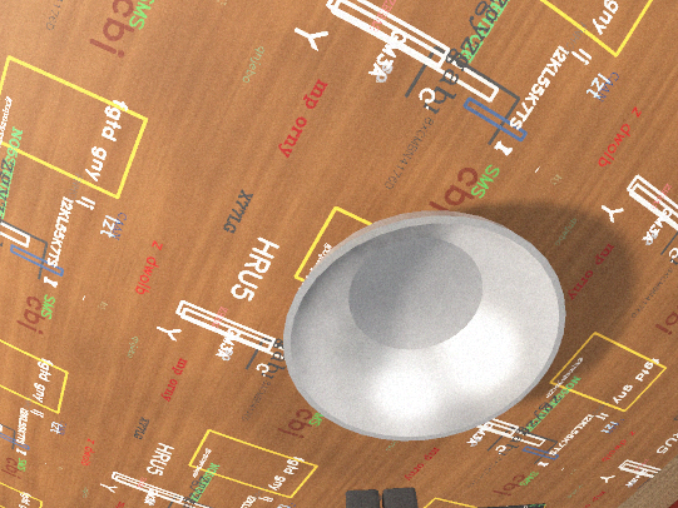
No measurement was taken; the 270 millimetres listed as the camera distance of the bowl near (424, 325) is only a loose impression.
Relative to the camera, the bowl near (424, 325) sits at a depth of 259 millimetres.
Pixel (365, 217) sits 234 millimetres from the camera.
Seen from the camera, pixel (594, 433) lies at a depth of 314 millimetres.
